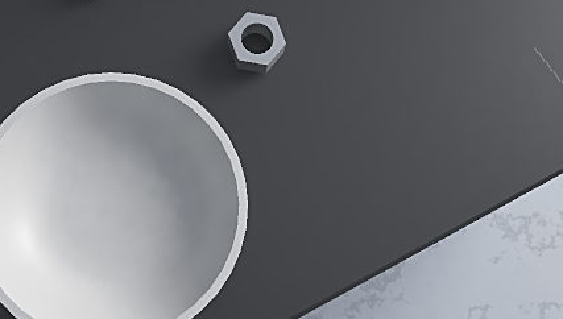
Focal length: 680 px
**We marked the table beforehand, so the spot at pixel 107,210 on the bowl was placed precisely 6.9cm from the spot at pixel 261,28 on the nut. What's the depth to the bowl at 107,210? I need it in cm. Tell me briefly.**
18.7cm.

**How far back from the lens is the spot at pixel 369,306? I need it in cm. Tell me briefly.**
Depth: 81.3cm.

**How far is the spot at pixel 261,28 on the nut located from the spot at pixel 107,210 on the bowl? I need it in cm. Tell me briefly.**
6.9cm

